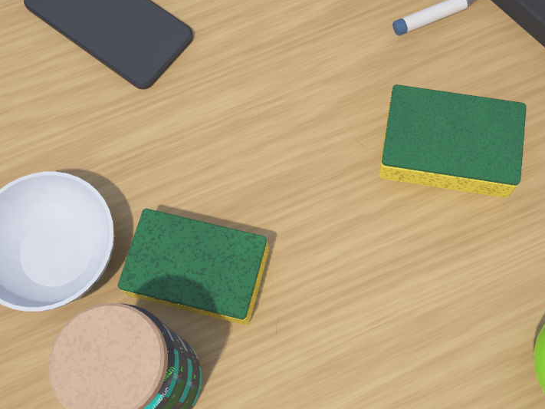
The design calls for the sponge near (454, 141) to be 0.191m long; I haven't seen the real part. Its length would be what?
0.108m
